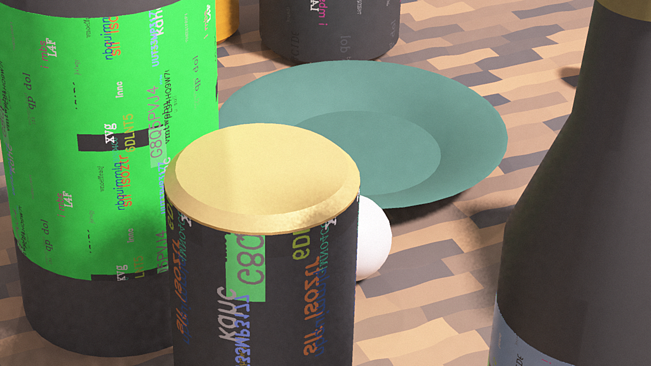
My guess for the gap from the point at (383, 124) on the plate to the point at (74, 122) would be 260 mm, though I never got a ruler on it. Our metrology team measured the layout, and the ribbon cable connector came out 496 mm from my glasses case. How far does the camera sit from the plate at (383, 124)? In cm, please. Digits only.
67.7
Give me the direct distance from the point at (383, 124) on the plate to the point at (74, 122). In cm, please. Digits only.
25.4
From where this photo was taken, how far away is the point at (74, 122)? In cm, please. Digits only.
45.6
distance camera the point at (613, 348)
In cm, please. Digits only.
33.9
